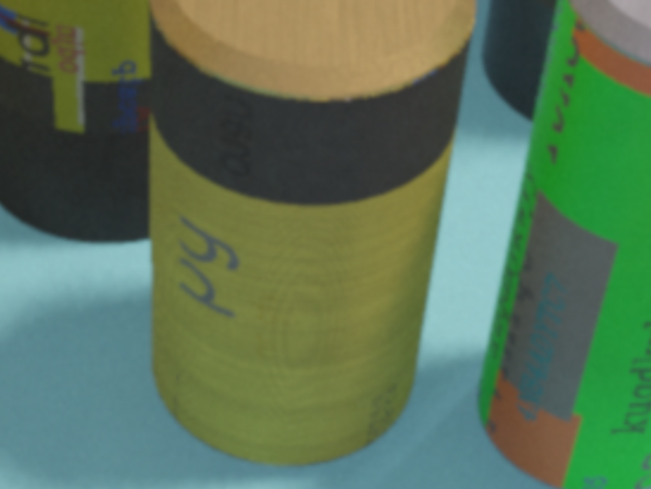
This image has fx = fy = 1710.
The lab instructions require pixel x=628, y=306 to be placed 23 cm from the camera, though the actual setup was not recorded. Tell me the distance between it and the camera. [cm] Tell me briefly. That's 36.2 centimetres.
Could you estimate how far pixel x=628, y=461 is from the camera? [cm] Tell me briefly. Somewhere near 39.8 centimetres.
